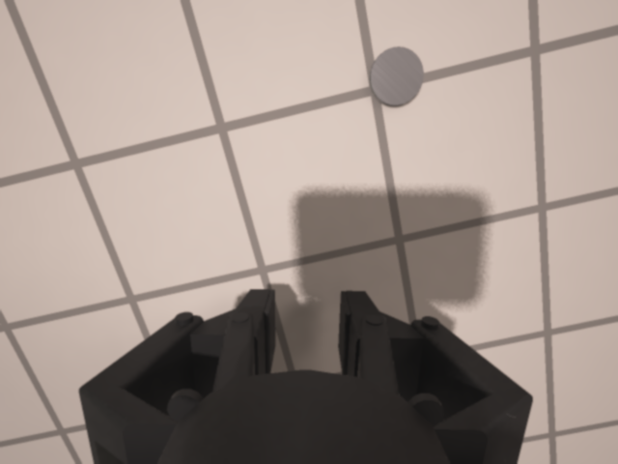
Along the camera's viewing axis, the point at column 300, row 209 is 11.7 cm out.
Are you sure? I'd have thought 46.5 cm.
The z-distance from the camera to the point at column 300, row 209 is 11.7 cm.
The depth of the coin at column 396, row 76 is 10.4 cm.
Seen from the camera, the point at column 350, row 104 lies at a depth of 10.8 cm.
